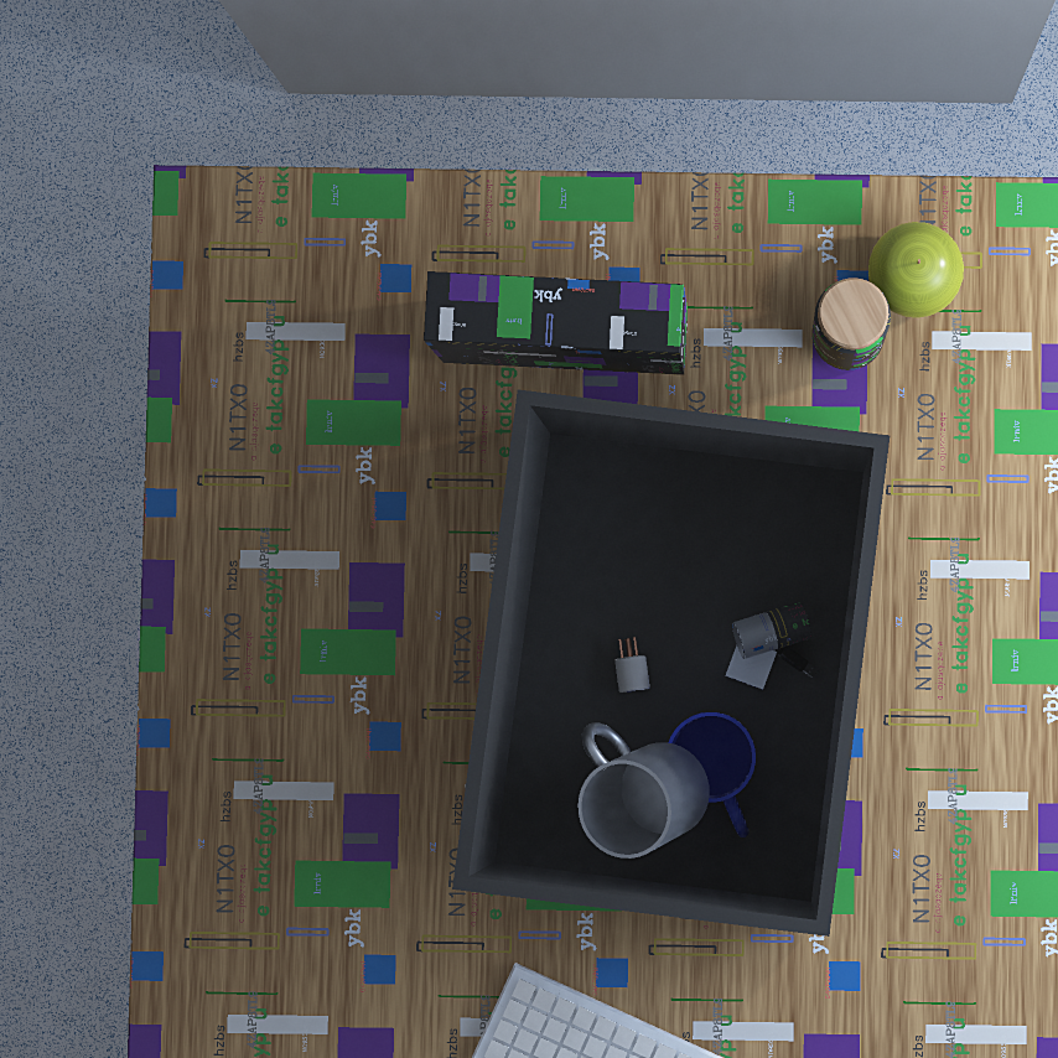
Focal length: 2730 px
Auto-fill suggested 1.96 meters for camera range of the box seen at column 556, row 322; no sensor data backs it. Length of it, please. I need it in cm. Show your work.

Depth ≈ 225.9 cm
Opposite edges: (426, 316), (685, 329)
Apparent size = √((685 - 426)² + (329 - 316)²) = 259 px
Actual size = depth · apparent size / focal length = 225.9 · 259 / 2730 = 21.4 cm
